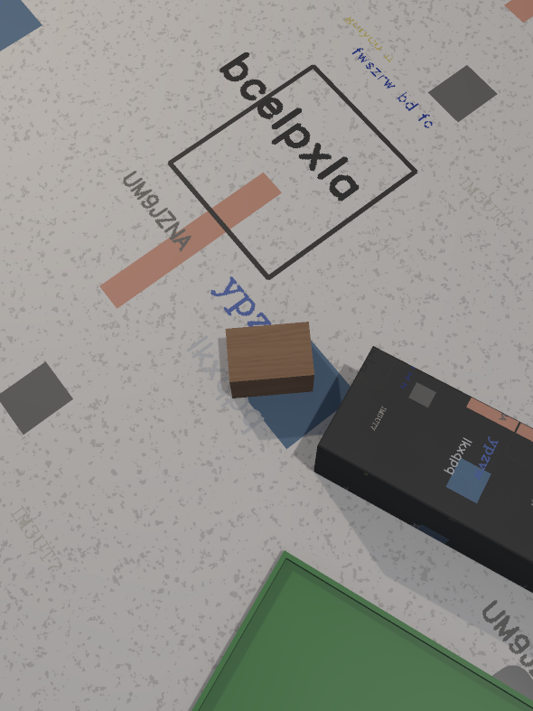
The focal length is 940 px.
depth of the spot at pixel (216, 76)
660 mm.
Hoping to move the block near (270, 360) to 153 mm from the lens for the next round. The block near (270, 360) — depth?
554 mm.
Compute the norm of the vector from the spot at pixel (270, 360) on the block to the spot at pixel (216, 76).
230 mm.
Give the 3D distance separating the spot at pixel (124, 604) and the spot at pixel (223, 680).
71 mm.
